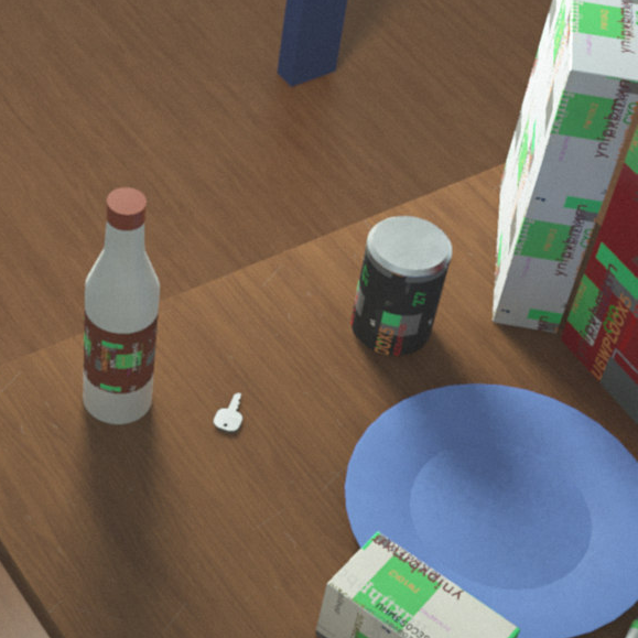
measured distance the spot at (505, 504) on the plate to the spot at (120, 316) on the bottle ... 0.362 m
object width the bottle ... 0.058 m
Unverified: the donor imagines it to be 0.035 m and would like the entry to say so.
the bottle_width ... 0.058 m
